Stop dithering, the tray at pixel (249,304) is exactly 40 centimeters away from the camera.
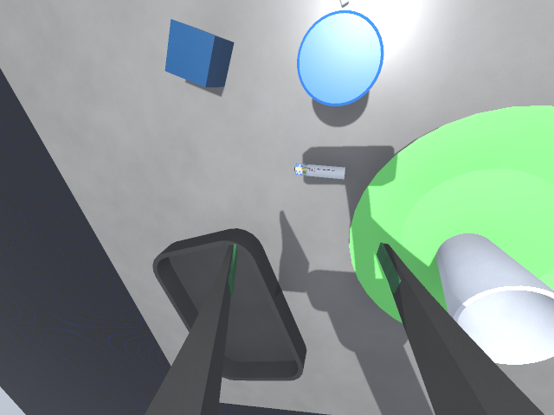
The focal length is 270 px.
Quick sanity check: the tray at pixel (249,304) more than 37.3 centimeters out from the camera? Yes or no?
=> yes
